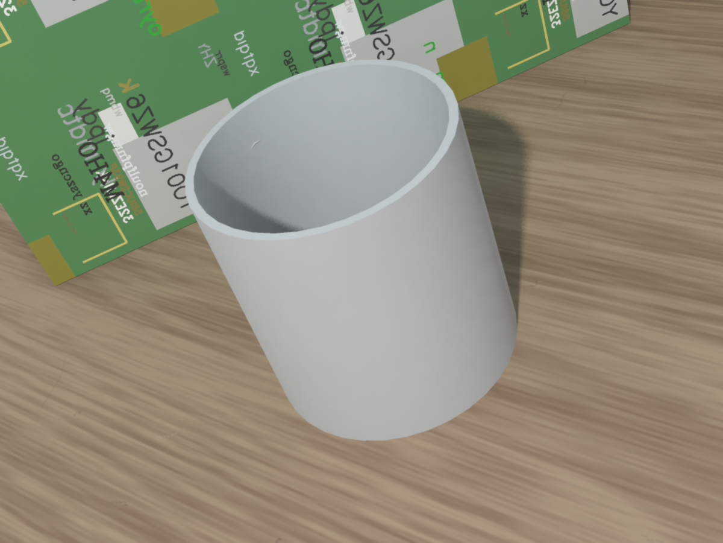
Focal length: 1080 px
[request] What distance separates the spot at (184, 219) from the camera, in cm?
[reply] approx. 49.6 cm
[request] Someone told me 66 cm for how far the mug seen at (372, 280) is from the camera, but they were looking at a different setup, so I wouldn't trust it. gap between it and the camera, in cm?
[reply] approx. 32.4 cm
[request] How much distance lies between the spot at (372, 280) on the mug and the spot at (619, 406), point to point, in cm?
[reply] approx. 9.7 cm
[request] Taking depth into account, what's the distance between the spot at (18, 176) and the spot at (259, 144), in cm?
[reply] approx. 13.1 cm
